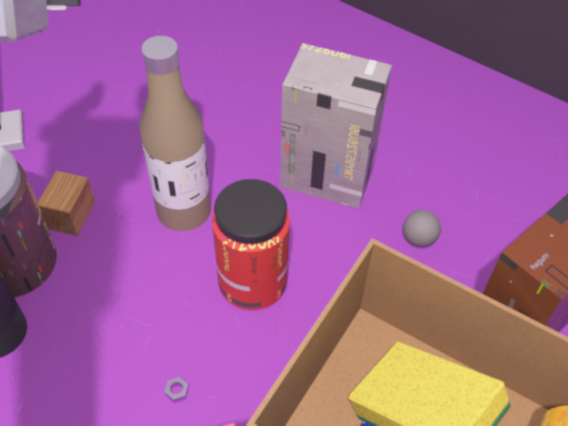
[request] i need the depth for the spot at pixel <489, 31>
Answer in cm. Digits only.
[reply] 92.9
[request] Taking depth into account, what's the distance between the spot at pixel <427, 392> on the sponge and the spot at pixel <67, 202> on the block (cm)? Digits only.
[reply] 41
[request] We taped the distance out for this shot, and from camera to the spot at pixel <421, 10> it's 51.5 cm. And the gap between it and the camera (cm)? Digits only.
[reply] 51.5
